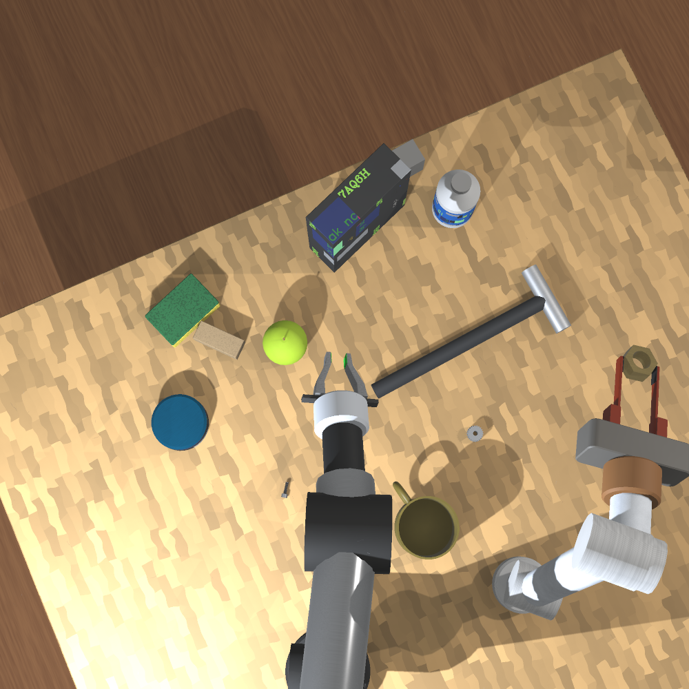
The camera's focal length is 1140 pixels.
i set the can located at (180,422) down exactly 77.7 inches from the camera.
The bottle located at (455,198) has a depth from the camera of 76.2 inches.
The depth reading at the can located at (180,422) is 77.7 inches.
